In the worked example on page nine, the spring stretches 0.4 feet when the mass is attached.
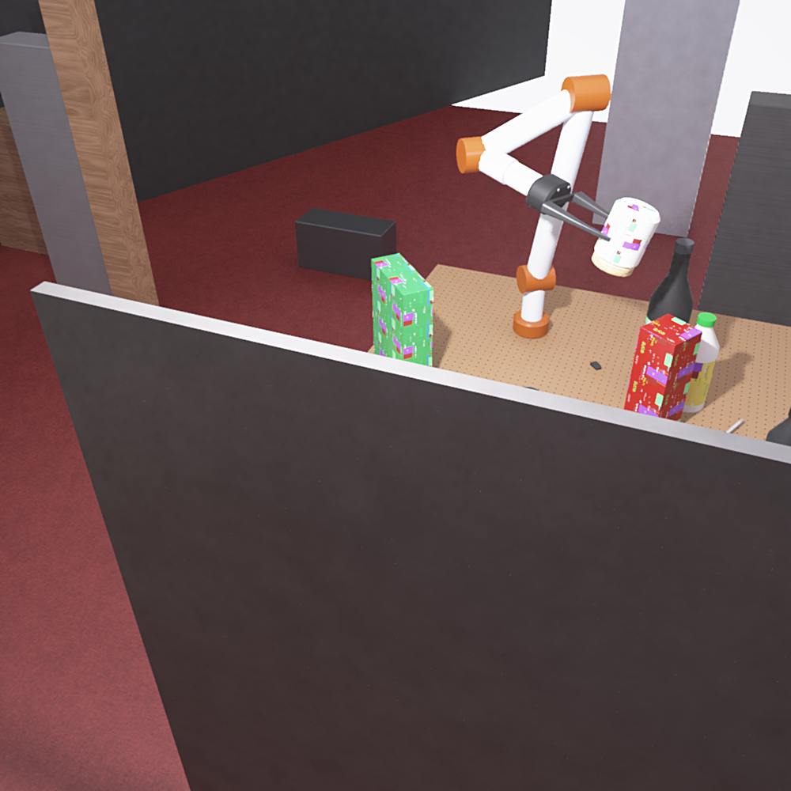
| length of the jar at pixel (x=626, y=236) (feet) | 0.4 |
